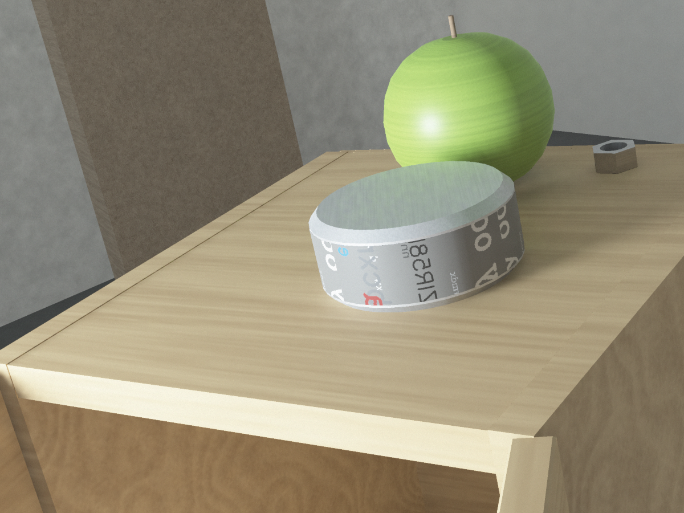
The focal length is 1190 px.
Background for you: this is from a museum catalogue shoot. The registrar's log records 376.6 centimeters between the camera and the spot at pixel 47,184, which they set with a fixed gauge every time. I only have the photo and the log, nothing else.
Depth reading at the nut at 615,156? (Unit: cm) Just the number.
49.3

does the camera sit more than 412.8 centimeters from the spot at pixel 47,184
no

